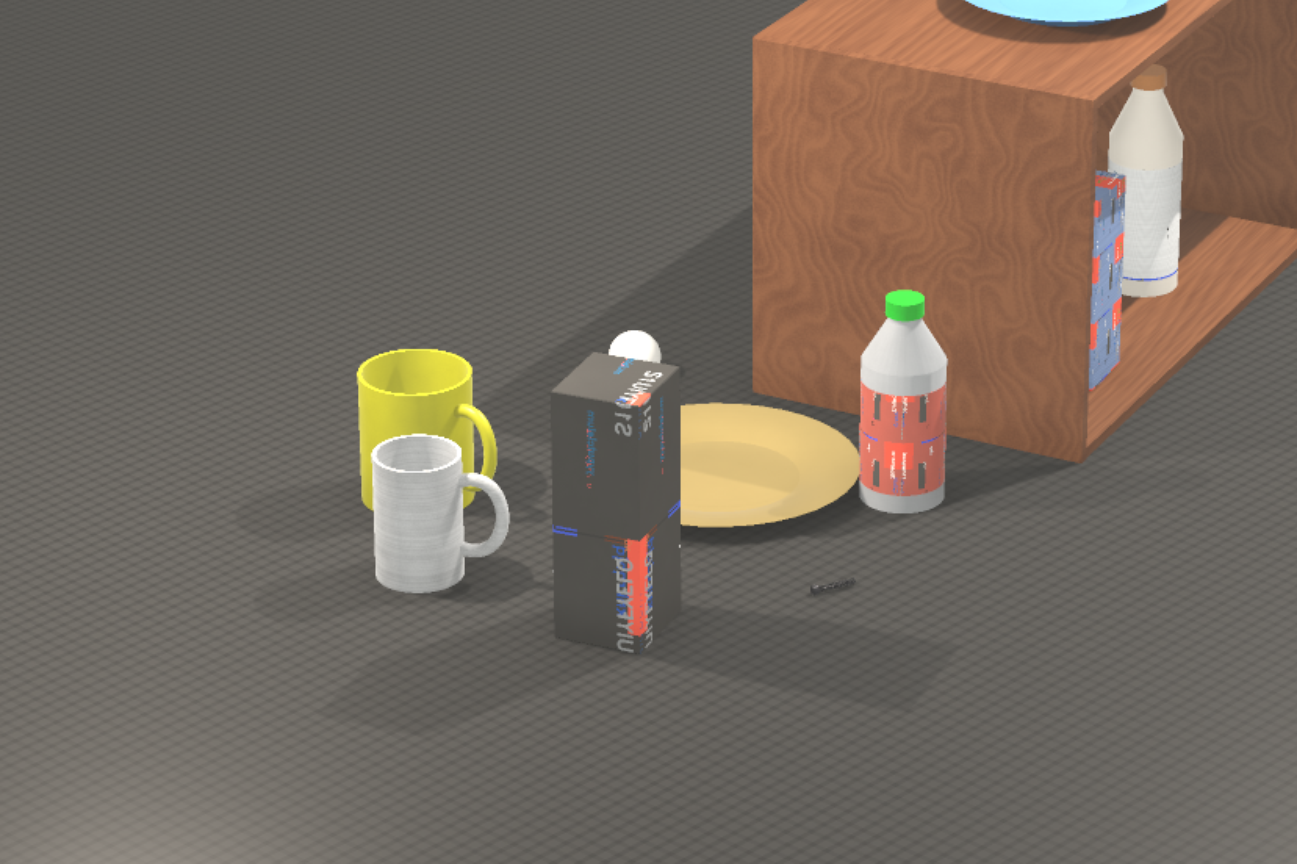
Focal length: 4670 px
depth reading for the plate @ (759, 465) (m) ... 3.67
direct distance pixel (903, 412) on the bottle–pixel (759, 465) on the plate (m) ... 0.16
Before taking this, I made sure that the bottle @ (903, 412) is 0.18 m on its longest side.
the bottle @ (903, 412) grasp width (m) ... 0.07
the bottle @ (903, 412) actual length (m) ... 0.18
